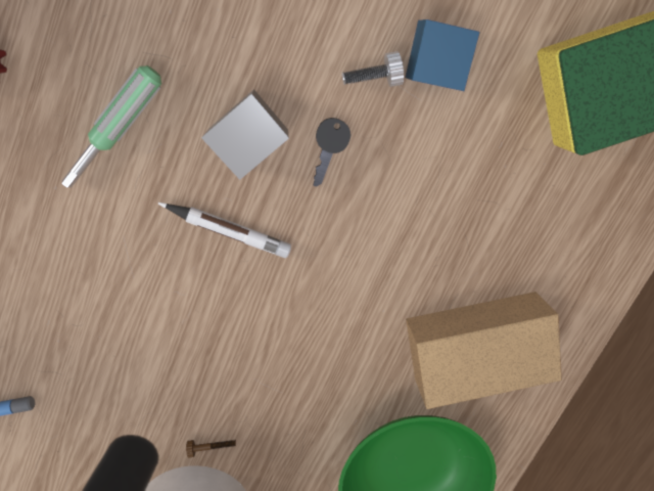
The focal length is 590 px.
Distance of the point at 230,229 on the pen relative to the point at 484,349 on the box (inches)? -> about 7.2 inches
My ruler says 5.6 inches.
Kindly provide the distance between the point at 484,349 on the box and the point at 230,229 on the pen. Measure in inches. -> 5.6 inches
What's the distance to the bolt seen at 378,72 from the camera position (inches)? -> about 10.5 inches
